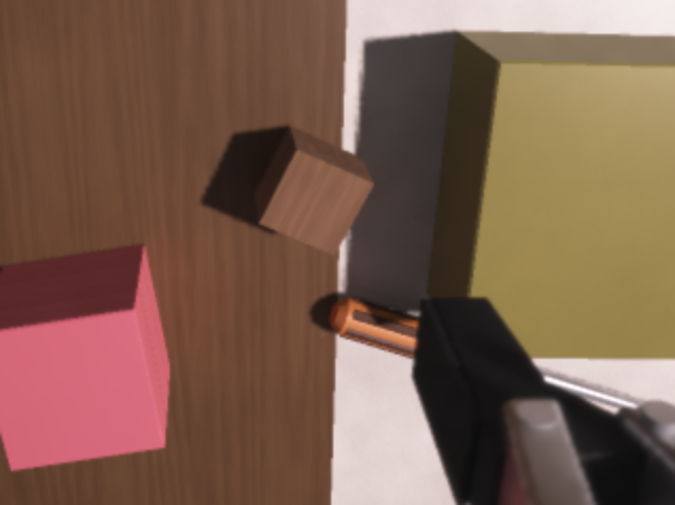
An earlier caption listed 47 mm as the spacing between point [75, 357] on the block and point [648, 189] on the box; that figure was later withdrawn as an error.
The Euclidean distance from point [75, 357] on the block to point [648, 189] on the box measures 186 mm.
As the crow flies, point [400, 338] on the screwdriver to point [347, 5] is 122 mm.
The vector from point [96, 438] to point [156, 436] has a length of 20 mm.
